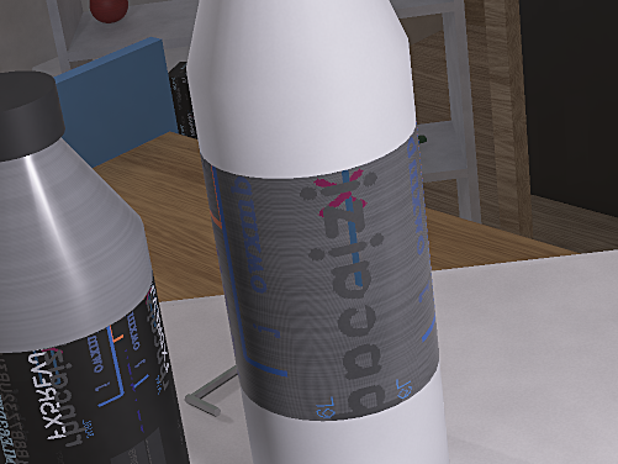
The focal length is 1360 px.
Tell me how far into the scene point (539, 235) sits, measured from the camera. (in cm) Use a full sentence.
The z-distance from the camera to point (539, 235) is 315.3 centimetres.
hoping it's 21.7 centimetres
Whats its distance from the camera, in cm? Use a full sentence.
Point (539, 235) has a depth from the camera of 315.3 centimetres.
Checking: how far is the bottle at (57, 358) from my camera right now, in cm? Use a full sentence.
The z-distance from the camera to the bottle at (57, 358) is 34.5 centimetres.
